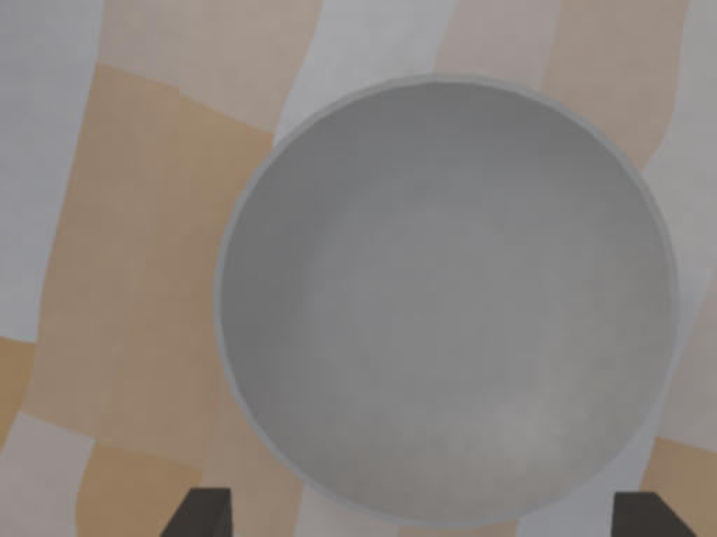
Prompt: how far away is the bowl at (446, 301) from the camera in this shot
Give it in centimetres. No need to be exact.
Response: 24 cm

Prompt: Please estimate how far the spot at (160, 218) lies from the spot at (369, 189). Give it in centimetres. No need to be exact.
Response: 9 cm

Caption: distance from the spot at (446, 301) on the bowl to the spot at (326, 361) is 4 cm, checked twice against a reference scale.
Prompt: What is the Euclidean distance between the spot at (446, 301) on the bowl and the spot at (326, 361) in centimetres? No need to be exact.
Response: 4 cm

